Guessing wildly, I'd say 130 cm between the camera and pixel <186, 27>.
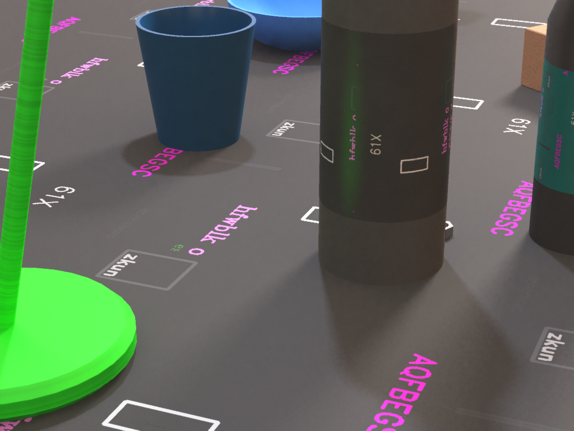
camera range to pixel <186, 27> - 96.4 cm.
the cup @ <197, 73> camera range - 89.8 cm.
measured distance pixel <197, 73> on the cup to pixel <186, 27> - 7.9 cm.
